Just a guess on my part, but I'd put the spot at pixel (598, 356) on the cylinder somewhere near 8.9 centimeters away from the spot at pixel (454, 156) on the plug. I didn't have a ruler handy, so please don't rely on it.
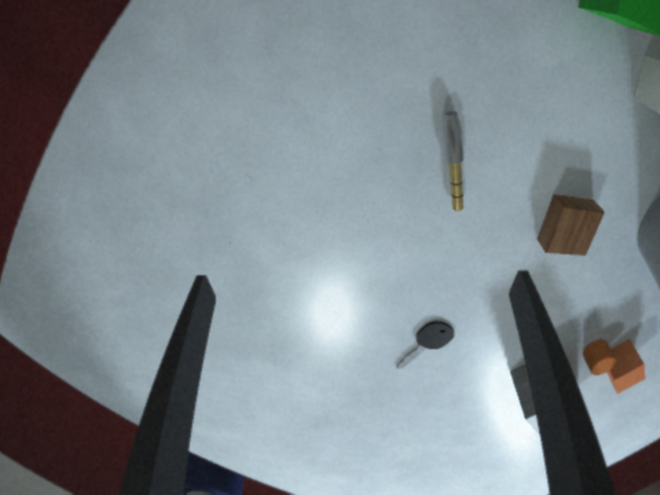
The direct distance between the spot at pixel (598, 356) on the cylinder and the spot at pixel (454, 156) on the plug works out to 22 centimeters.
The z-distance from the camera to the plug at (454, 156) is 18.8 centimeters.
